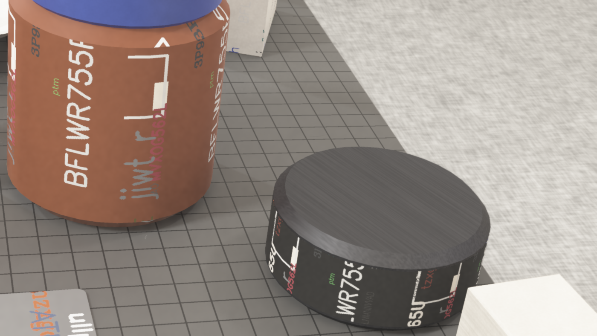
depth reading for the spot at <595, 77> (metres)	2.752
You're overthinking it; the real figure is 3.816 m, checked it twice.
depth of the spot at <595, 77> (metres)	3.816
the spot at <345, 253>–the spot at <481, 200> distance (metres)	2.501
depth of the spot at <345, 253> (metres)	0.594
